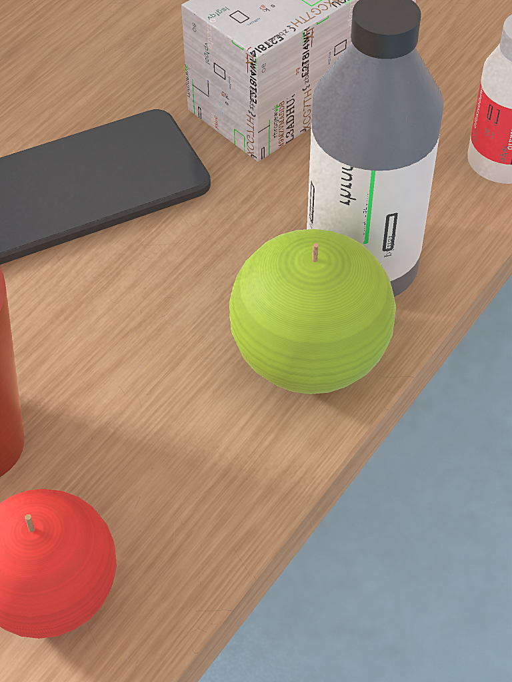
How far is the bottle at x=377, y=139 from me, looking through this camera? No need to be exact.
approximately 54 centimeters
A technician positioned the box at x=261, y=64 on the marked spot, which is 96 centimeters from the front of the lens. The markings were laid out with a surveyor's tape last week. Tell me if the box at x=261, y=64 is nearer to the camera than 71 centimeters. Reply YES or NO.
NO
